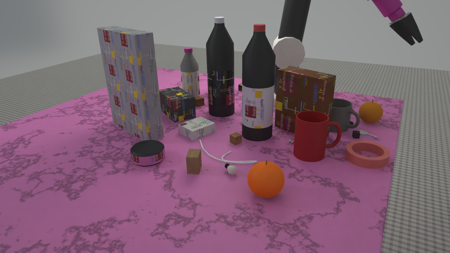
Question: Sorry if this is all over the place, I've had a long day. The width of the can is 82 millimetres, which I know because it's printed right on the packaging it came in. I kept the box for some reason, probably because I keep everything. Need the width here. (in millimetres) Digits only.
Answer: 82

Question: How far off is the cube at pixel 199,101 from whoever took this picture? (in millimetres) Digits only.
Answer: 1179

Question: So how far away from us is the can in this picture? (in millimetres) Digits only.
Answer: 810

